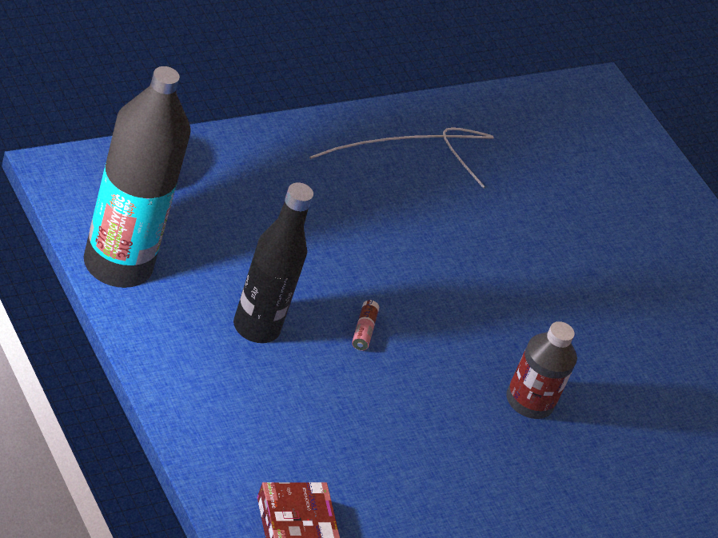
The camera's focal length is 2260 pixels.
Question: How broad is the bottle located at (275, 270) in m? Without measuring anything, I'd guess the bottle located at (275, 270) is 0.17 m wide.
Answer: 0.06

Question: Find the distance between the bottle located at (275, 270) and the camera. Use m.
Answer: 2.67

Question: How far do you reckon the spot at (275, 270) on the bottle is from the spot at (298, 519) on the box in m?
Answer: 0.31

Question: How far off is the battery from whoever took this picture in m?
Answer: 2.79

